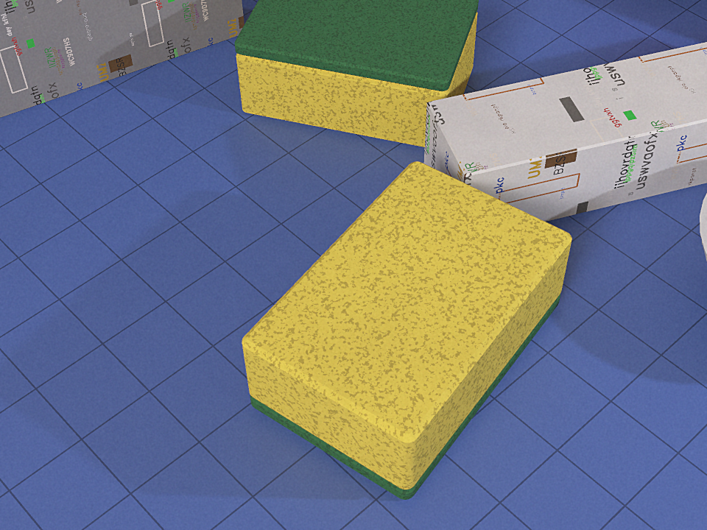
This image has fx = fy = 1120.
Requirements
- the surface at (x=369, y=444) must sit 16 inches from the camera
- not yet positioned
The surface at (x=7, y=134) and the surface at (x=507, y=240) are 9.2 inches apart.
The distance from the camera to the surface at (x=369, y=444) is 14.4 inches.
